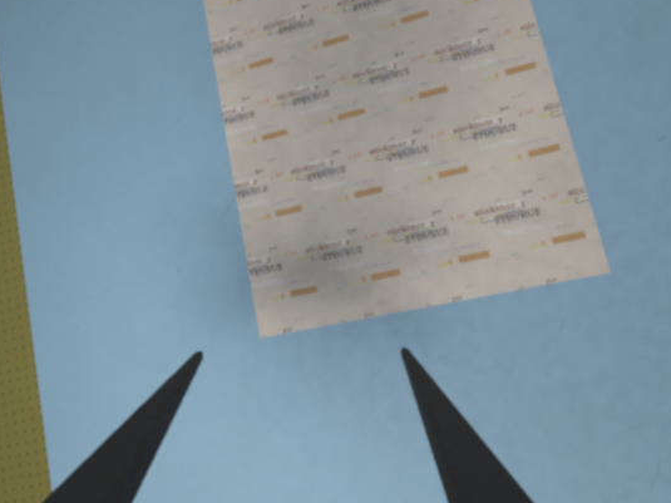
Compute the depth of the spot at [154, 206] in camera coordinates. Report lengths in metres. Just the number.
0.254
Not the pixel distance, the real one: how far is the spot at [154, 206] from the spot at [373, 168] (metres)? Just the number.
0.154
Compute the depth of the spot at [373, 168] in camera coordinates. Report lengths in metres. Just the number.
0.229
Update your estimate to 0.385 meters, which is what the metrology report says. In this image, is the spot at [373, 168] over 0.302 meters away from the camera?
Yep
